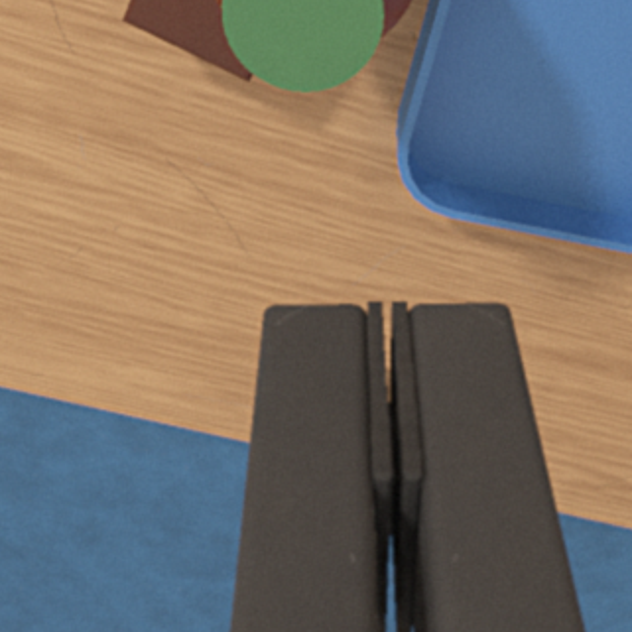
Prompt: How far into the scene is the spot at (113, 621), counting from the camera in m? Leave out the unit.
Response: 1.777

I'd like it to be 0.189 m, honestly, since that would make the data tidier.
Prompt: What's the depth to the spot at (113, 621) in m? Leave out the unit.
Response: 1.777

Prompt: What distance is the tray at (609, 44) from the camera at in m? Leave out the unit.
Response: 0.287

